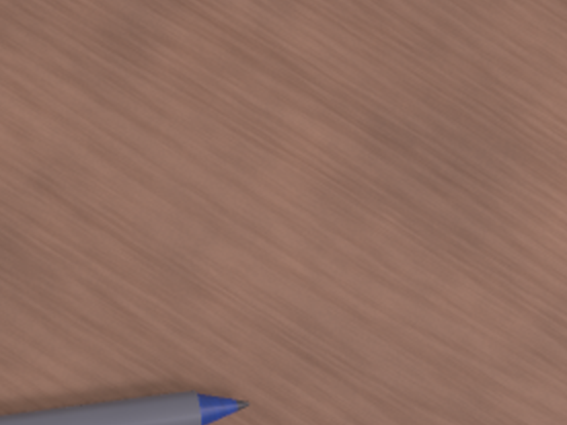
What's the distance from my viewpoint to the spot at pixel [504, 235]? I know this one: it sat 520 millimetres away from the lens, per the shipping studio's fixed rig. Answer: 520 millimetres from the camera.
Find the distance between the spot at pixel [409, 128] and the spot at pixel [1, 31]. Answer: Straight line: 136 millimetres.
